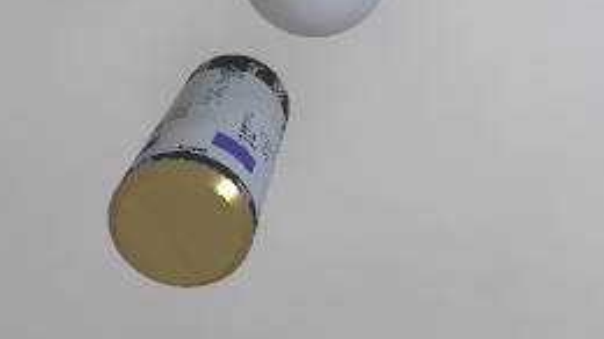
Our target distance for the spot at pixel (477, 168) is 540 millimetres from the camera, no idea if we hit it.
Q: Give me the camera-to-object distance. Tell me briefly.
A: Around 434 millimetres.
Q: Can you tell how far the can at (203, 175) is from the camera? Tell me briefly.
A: The camera is 302 millimetres from the can at (203, 175).
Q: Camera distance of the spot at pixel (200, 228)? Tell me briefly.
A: I'd estimate 309 millimetres.
